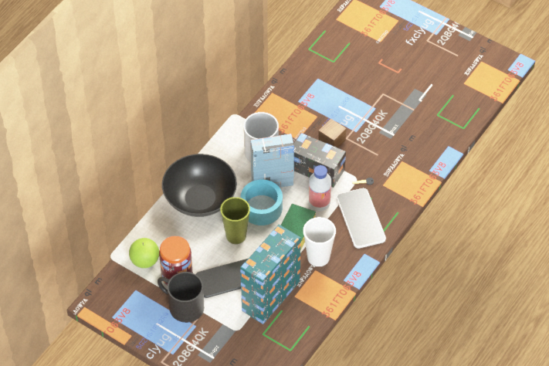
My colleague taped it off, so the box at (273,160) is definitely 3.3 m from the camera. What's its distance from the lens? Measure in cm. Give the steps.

Depth = 330.0 cm (as stated)
So the depth is 330.0 cm.
